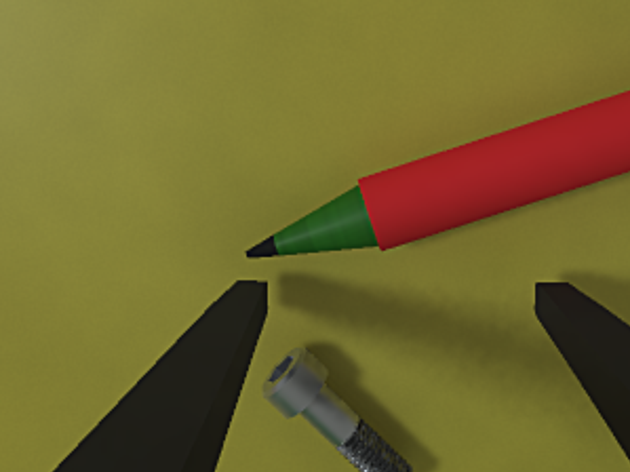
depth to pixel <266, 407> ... 0.168 m
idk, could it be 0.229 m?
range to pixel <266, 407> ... 0.168 m
